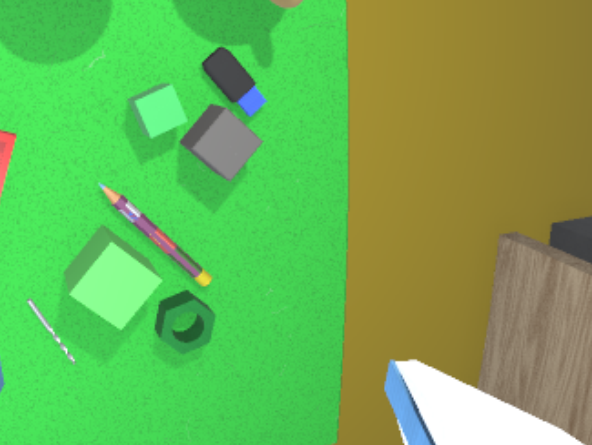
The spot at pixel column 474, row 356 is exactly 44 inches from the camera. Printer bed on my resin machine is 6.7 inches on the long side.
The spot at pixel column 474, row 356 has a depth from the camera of 44 inches.
